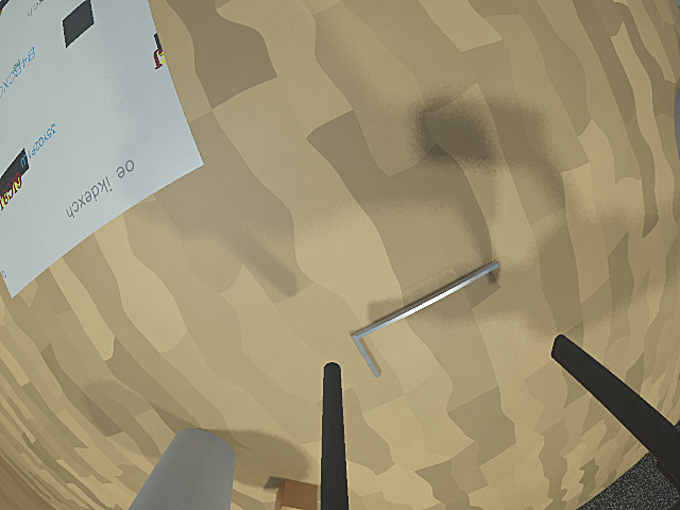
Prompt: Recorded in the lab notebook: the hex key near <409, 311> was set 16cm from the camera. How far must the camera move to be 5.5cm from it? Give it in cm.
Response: 10.5cm

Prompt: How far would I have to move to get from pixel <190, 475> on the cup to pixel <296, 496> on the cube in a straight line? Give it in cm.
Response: 9cm

